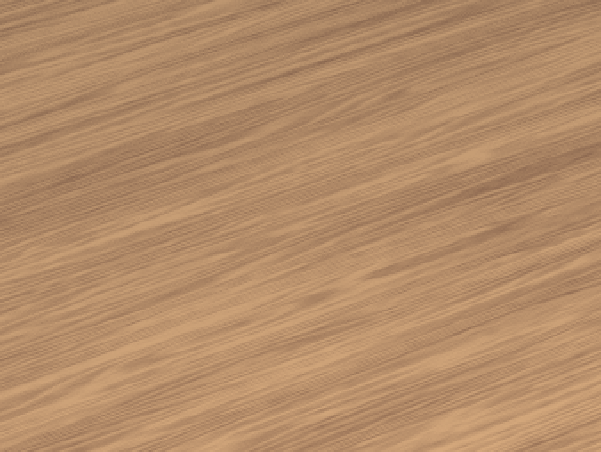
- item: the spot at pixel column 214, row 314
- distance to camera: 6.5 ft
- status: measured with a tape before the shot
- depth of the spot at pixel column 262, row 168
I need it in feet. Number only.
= 7
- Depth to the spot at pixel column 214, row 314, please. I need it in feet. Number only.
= 6.5
